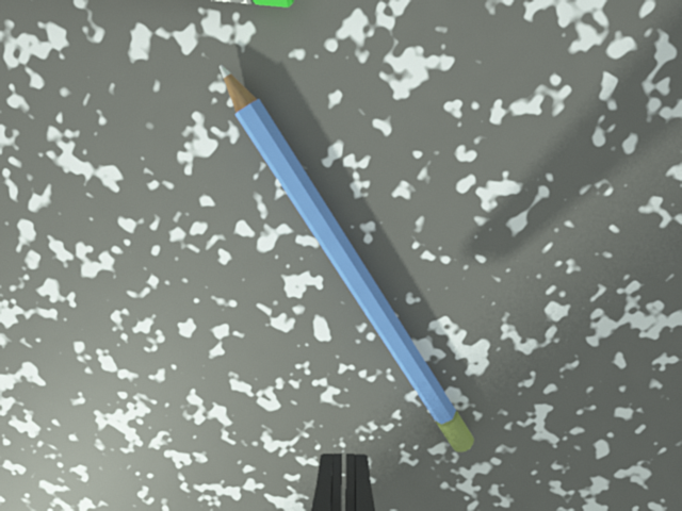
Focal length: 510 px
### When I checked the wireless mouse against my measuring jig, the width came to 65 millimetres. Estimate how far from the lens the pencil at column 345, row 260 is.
Approx. 149 millimetres.

